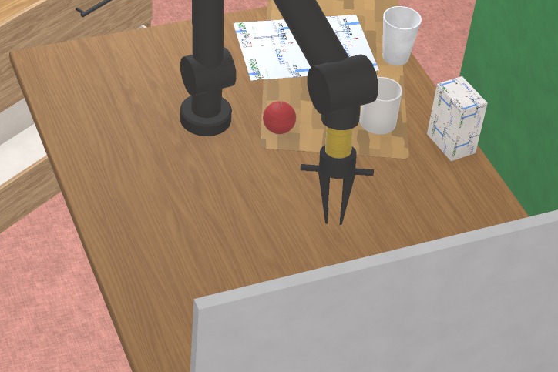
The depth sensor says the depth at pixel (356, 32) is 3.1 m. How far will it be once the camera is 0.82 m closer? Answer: It works out to 2.28 m.
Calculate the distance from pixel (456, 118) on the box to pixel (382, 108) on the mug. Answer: Straight line: 0.16 m.
